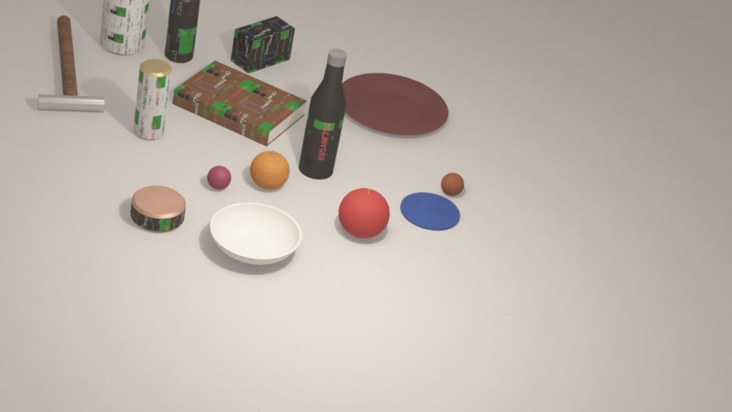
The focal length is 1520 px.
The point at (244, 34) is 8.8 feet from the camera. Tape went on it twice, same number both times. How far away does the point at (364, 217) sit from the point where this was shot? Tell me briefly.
7.6 feet from the camera.

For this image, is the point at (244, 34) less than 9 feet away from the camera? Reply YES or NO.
YES

